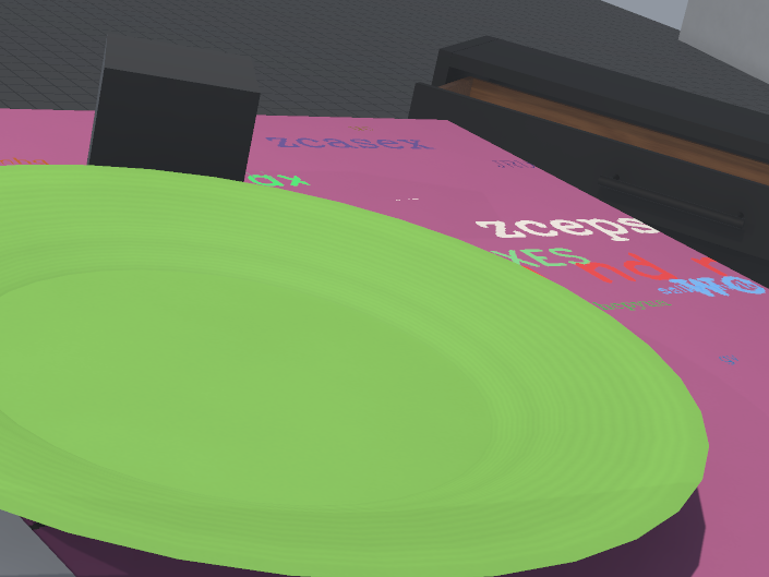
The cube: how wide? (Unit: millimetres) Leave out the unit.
36

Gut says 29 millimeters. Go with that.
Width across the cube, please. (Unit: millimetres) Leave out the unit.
36

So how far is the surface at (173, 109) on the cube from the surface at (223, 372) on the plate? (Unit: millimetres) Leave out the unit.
91

